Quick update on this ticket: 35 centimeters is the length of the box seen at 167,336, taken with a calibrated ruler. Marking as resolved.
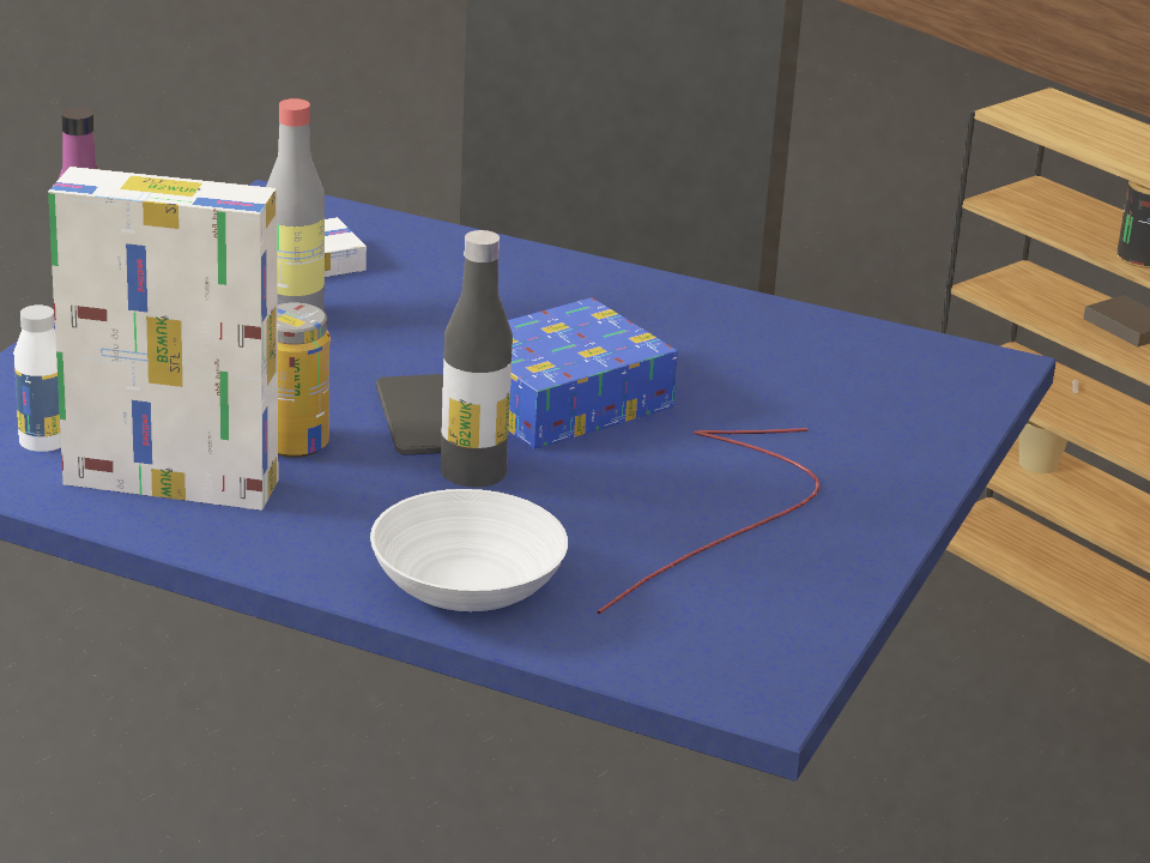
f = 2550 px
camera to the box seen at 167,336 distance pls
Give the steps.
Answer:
Real size ≈ 35.0 cm (as stated)
Edge pixels: (162, 176), (162, 496)
Apparent size = 496 − 176 = 320 px
Depth = focal length × real size / apparent size = 2550 × 35.0 / 320 = 278.9 cm
